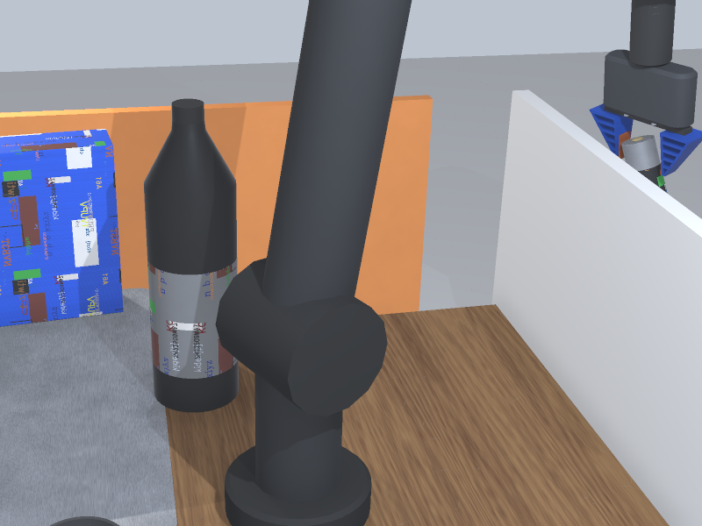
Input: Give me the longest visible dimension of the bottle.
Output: 31.6cm
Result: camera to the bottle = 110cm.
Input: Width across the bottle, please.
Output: 8.8cm
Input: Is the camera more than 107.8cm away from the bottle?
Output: yes
